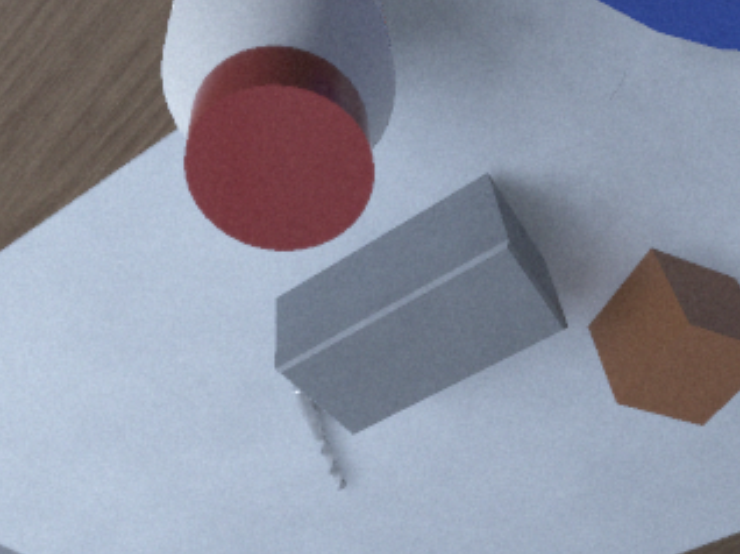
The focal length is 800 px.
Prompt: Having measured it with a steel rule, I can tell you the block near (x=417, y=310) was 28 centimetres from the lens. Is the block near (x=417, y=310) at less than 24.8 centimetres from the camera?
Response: No

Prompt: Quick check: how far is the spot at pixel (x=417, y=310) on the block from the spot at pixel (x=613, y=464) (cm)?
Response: It comes to 20.2 centimetres.

